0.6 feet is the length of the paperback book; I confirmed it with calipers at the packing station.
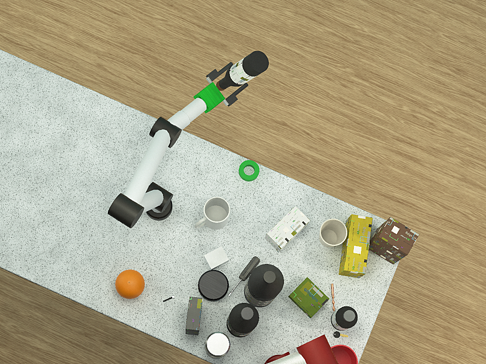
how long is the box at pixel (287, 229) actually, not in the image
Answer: 0.4 feet
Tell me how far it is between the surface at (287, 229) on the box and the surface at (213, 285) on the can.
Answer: 0.8 feet
